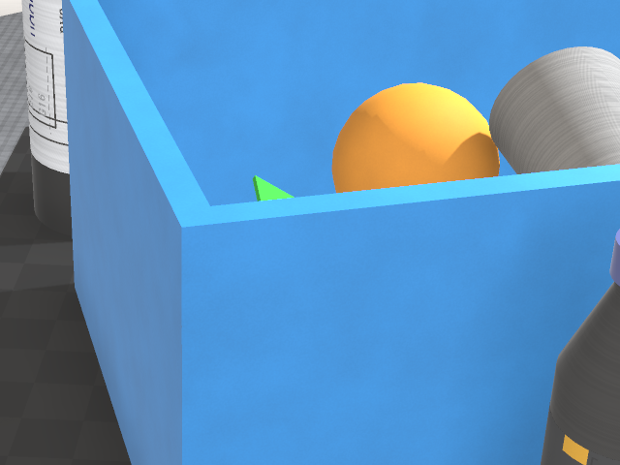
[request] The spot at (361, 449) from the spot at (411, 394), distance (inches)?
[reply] About 1.1 in, straight-line.
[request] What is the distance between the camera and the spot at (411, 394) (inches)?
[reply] It's about 19.4 in away.
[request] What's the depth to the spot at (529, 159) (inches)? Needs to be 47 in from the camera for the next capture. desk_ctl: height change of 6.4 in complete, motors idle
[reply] Approximately 23.1 in.
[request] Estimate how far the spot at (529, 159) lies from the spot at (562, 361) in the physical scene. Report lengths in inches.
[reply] 5.8 in
